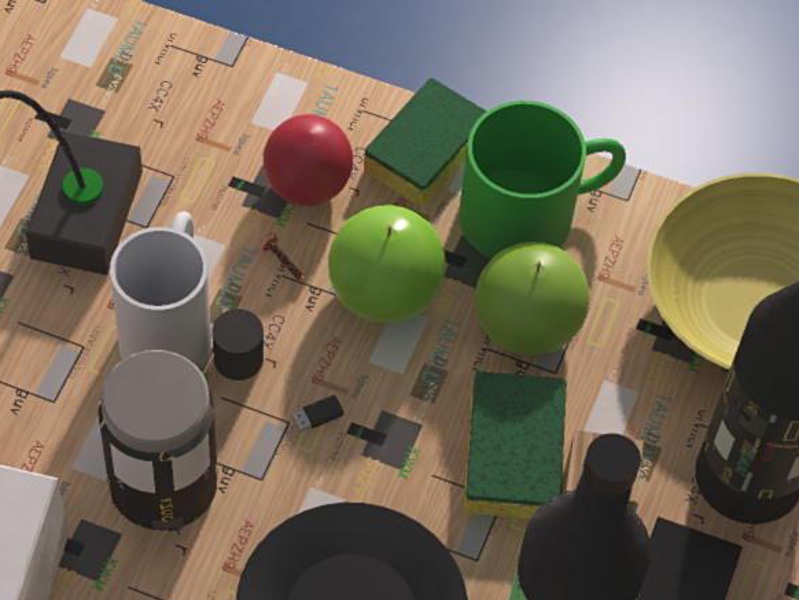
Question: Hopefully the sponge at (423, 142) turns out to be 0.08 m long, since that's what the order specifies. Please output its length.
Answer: About 0.09 m.

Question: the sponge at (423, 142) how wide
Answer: Around 0.06 m, I'd say.

